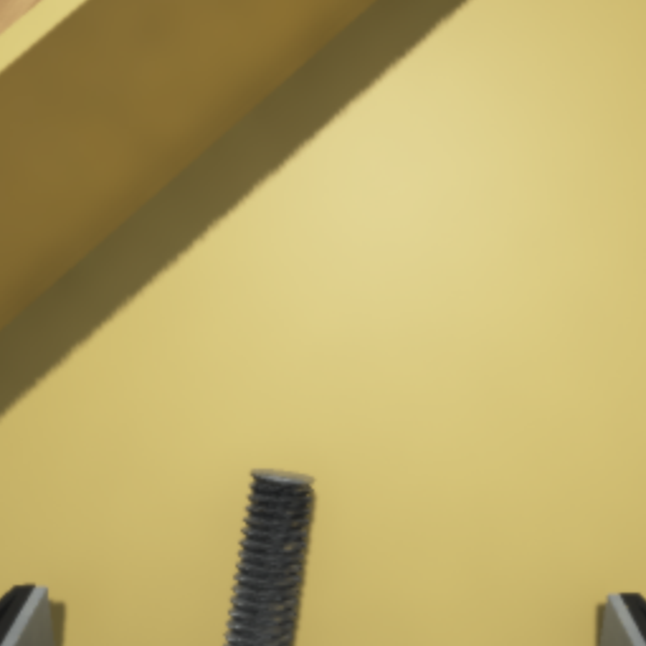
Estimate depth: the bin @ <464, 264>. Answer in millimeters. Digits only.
142

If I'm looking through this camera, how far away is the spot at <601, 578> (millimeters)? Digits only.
134

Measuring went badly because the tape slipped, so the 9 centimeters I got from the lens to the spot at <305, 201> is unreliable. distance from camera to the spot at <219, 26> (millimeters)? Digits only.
116

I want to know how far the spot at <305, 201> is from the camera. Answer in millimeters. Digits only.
146

